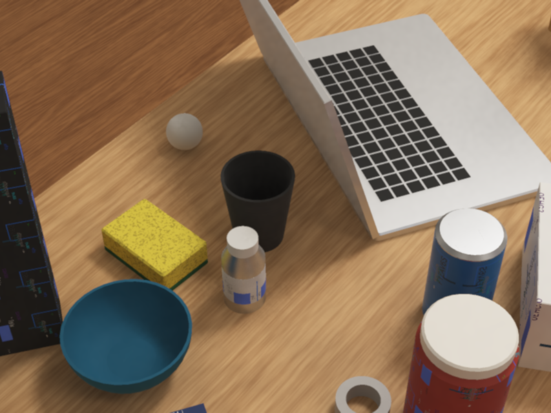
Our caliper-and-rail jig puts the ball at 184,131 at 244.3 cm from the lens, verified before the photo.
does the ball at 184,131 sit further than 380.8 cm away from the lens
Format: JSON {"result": false}
